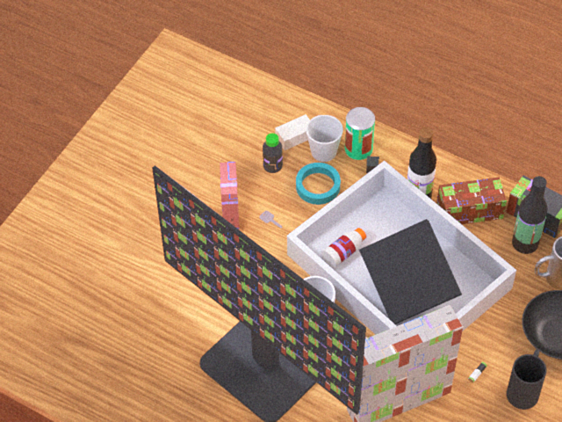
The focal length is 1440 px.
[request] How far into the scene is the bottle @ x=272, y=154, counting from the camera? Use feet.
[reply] 10.7 ft.
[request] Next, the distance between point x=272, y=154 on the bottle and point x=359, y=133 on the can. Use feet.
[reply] 0.7 ft.
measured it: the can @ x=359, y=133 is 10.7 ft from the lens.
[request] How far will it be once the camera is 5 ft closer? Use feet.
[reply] 5.7 ft.
